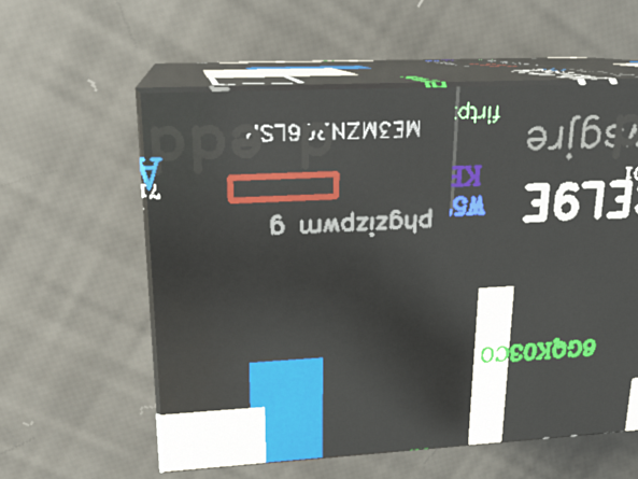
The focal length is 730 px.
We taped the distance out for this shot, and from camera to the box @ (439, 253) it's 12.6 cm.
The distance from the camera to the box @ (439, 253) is 12.6 cm.
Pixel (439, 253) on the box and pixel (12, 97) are 13 cm apart.
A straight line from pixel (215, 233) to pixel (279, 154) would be 1.6 cm long.
